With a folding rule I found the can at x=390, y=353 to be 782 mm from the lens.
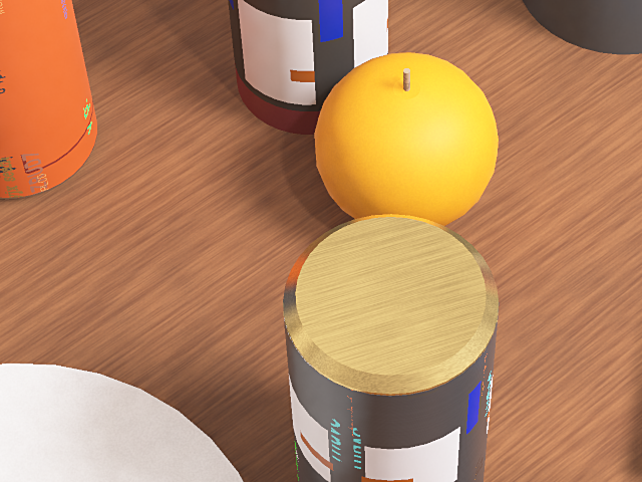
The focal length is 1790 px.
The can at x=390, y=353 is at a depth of 782 mm.
